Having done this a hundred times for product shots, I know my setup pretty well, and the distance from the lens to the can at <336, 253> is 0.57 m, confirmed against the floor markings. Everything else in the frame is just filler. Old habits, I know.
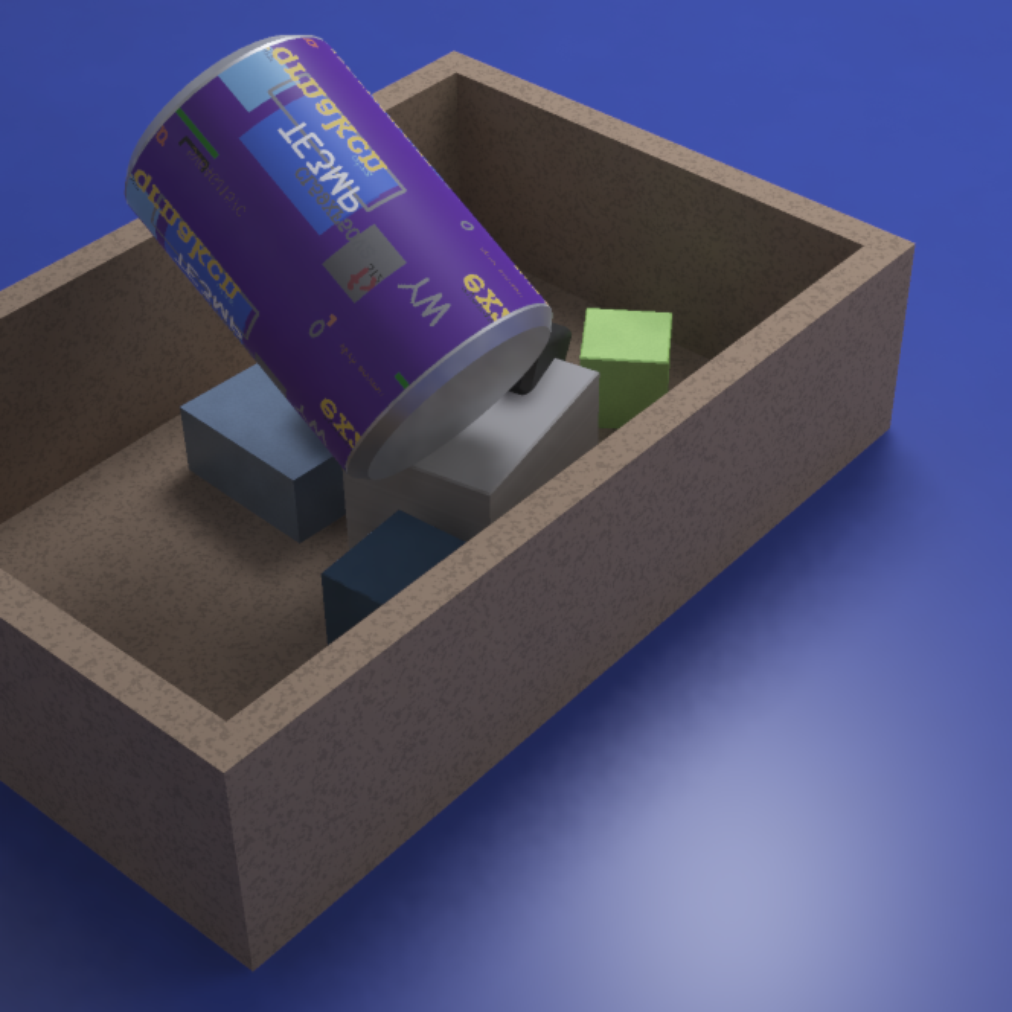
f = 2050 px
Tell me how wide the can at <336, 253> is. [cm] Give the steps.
Distance ≈ 57.0 cm, as given
Endpoints: (233, 334), (432, 168)
Size in pixels = sqrt((432 - 233)^2 + (334 - 168)^2) = 259 px
Real size = distance * size in pixels / focal length = 57.0 * 259 / 2050 = 7.2 cm
